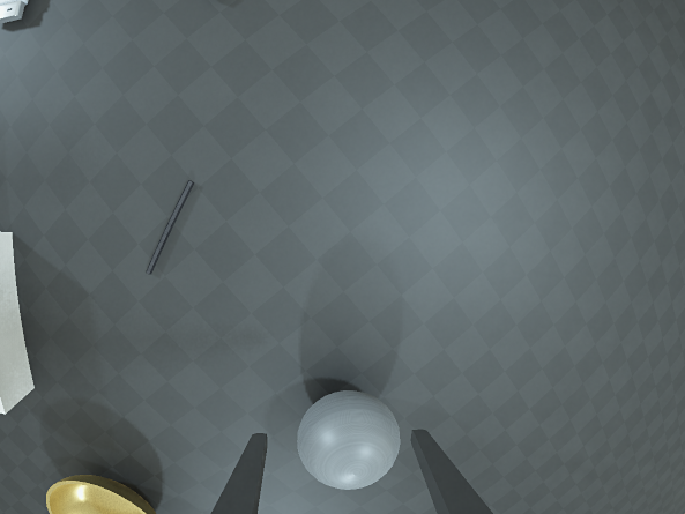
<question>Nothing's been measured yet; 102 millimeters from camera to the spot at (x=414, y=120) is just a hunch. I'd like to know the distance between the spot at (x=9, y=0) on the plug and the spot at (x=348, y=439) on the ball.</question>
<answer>324 millimeters</answer>
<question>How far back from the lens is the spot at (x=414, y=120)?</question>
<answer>200 millimeters</answer>
